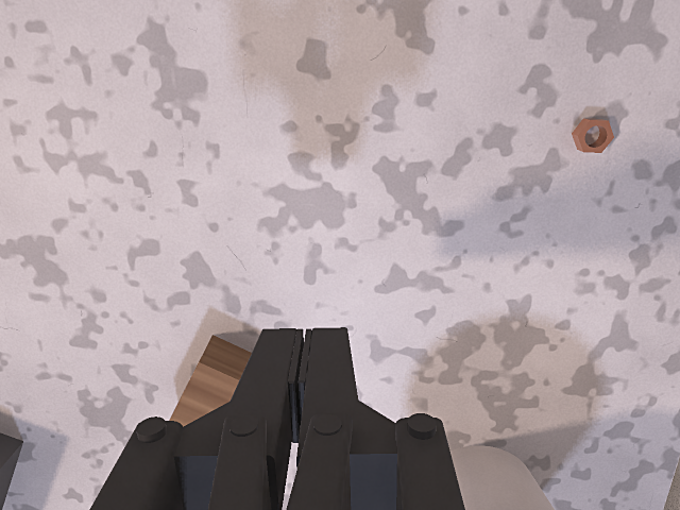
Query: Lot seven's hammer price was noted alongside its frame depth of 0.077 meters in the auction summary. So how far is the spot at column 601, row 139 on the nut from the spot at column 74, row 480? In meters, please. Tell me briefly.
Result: Estimated: 0.237 meters.
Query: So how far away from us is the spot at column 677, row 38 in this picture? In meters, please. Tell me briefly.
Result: 0.153 meters or so.
